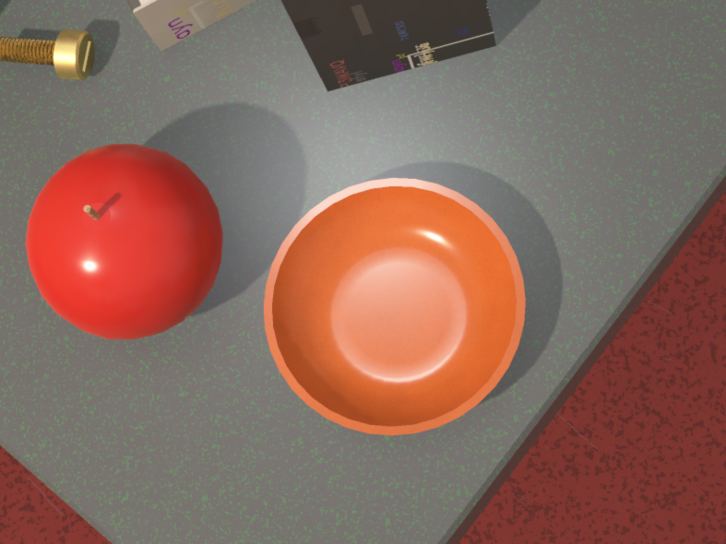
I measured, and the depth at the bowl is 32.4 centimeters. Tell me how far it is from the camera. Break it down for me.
Depth ≈ 32.4 cm, as given
Answer: 32.4 cm
